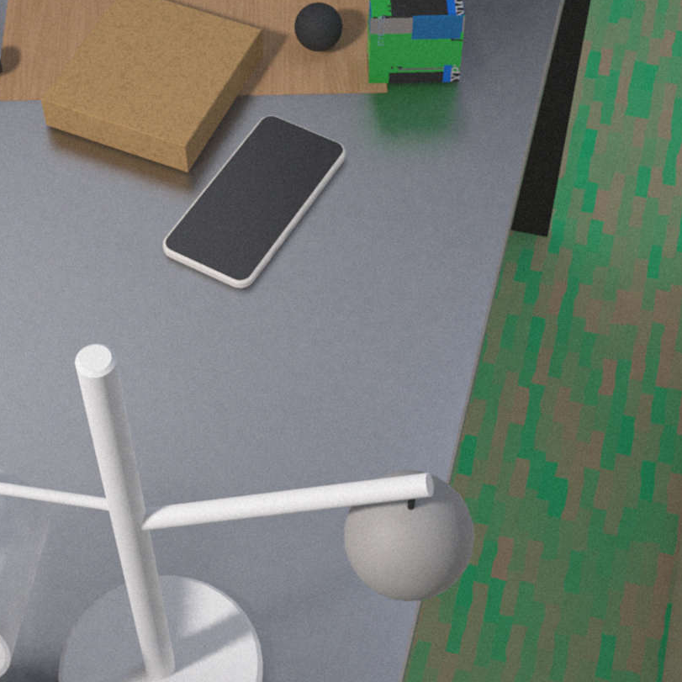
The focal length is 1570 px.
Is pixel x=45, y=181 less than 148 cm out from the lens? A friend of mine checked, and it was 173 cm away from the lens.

no

